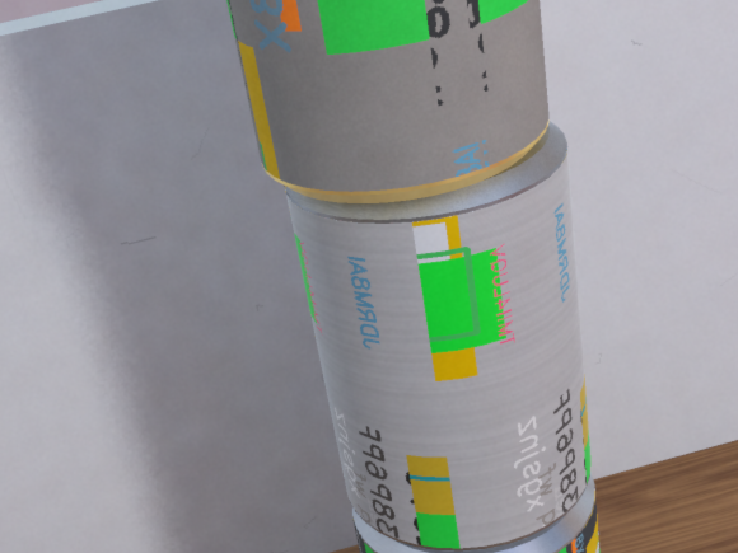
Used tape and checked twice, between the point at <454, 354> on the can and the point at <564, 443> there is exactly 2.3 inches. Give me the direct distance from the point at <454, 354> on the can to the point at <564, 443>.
2.3 inches
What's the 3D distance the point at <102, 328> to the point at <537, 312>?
9.1 inches
